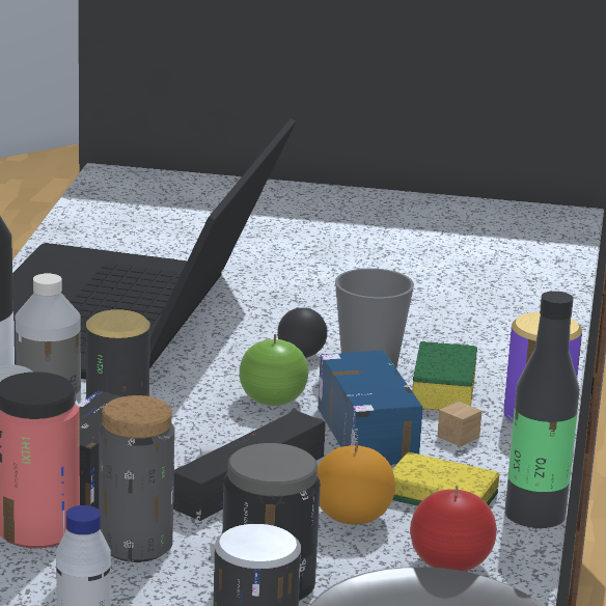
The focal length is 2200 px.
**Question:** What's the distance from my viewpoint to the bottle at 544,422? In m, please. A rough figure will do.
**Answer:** 2.1 m.

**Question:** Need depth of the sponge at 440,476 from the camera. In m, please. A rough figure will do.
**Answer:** 2.2 m.

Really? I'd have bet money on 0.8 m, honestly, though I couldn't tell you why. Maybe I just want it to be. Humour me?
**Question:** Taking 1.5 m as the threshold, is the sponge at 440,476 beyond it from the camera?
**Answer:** Yes.

